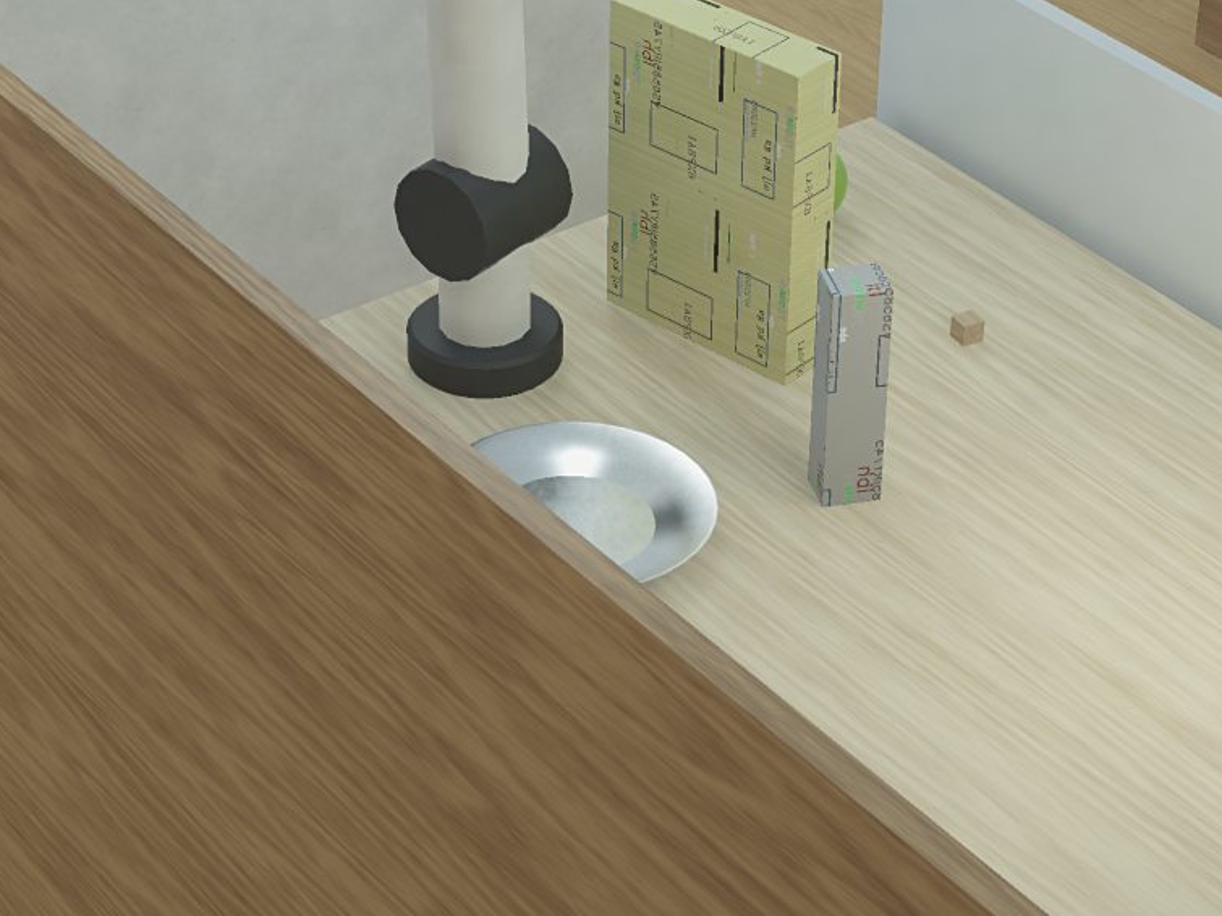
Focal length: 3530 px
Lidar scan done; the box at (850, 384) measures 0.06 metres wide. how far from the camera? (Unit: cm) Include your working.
Physical span ~ 6.0 cm (given)
Endpoints: (812, 382), (885, 386)
Span in the image = sqrt((885 - 812)**2 + (386 - 382)**2) = 73 px
Depth = focal length * physical span / span in the image = 3530 * 6.0 / 73 = 290.1 cm
